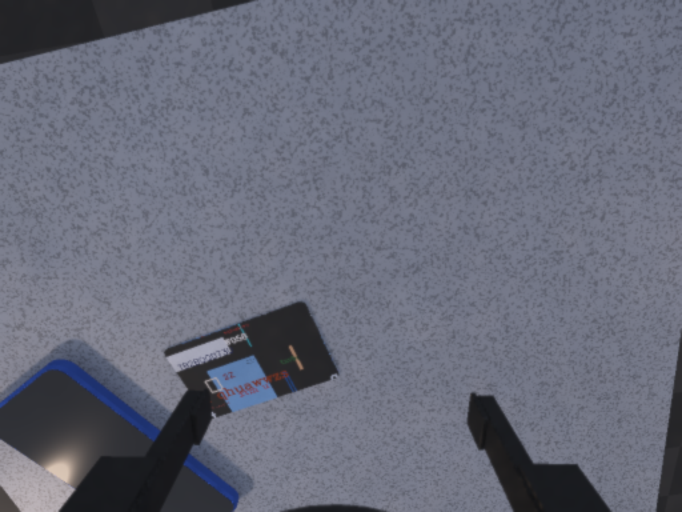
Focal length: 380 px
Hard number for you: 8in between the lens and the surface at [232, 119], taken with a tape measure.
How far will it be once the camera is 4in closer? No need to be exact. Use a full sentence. That would be 4in.
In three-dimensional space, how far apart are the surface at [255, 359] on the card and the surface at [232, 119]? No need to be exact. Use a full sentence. The straight-line distance between the surface at [255, 359] on the card and the surface at [232, 119] is 6in.
